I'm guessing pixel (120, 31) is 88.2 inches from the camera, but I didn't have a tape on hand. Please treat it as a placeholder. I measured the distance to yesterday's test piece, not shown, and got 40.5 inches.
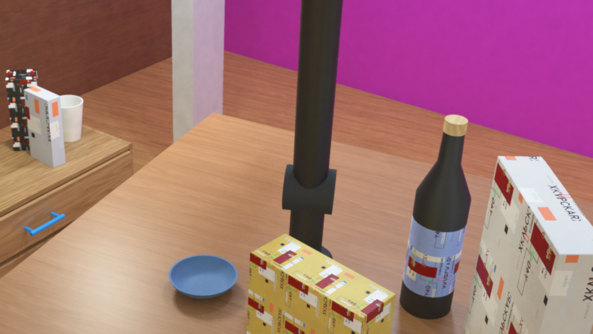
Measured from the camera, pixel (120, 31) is 160.7 inches away.
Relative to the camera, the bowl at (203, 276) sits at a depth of 48.5 inches.
